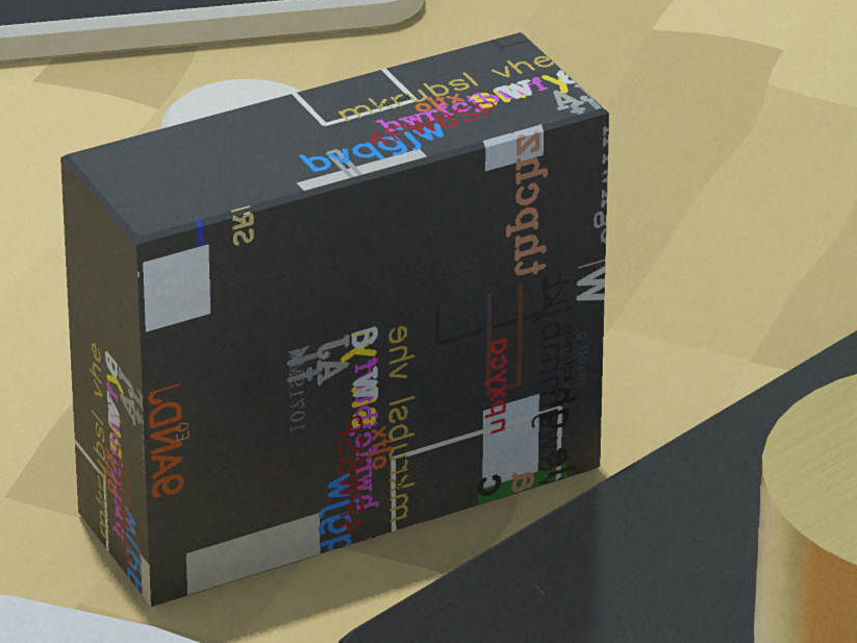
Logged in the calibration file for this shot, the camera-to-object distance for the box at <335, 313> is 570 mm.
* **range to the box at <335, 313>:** 570 mm
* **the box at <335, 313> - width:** 72 mm
